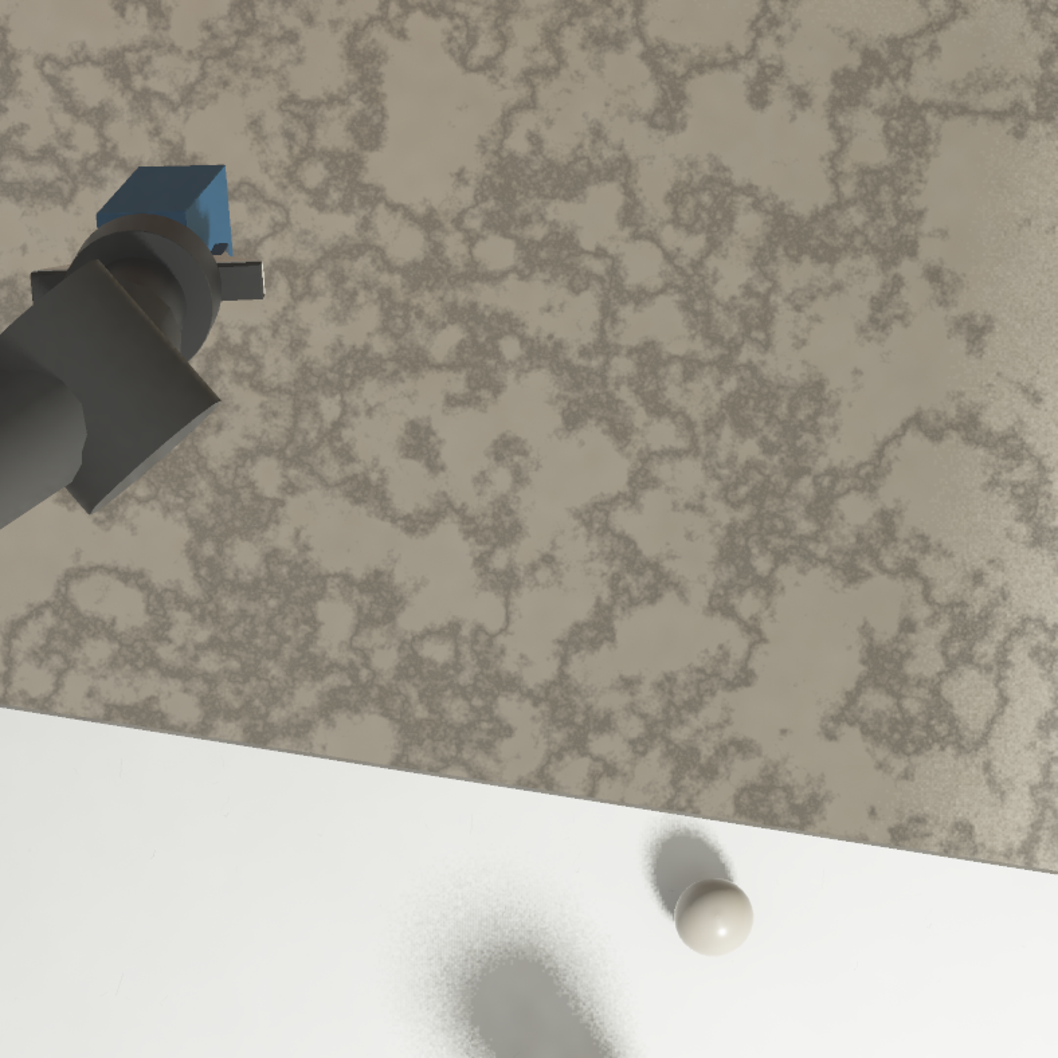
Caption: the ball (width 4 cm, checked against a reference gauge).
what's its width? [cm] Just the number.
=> 4
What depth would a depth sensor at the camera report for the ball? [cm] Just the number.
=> 301
